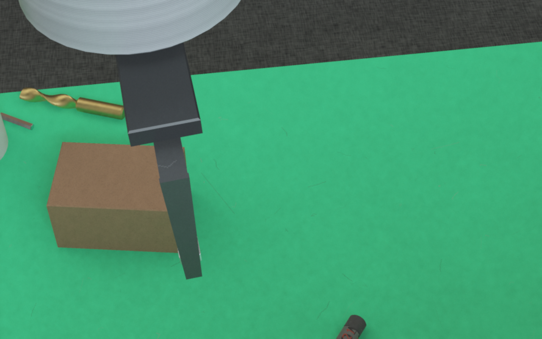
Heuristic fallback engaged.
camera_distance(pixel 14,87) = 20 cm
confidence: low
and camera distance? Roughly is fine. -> Around 206 cm
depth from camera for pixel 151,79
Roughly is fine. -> Around 29 cm
